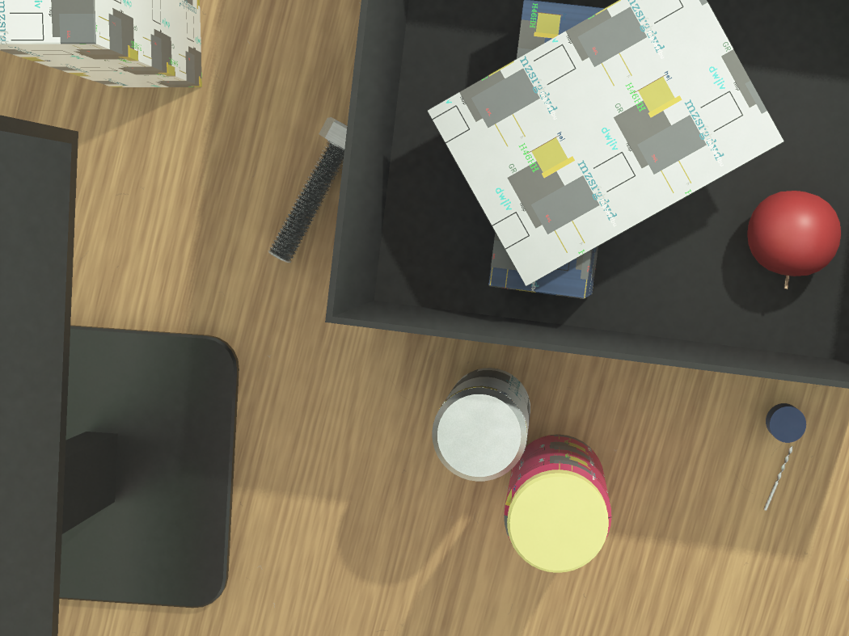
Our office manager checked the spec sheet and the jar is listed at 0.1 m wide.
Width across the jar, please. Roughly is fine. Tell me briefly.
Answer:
In reality, the jar is 0.1 m wide.
